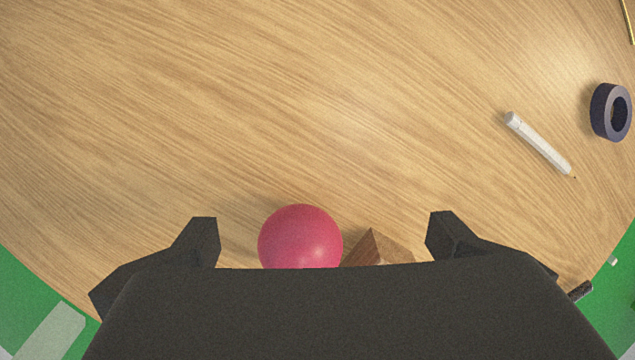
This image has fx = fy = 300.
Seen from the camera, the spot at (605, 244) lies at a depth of 23.6 cm.
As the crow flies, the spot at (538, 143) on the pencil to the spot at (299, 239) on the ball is 19.2 cm.
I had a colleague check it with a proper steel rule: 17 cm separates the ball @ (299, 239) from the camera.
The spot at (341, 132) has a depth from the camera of 19.9 cm.
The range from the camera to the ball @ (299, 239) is 17 cm.
